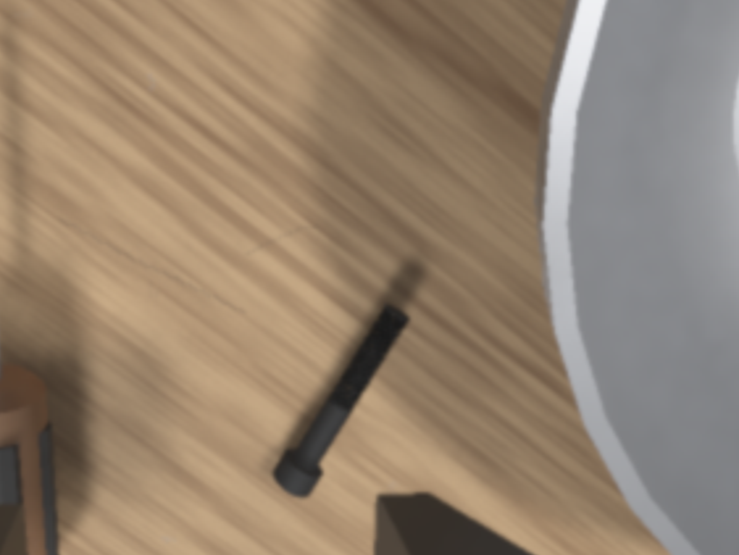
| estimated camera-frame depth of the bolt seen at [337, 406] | 0.184 meters. |
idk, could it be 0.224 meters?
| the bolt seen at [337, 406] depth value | 0.184 meters. |
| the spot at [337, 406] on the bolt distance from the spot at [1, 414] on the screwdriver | 0.066 meters. |
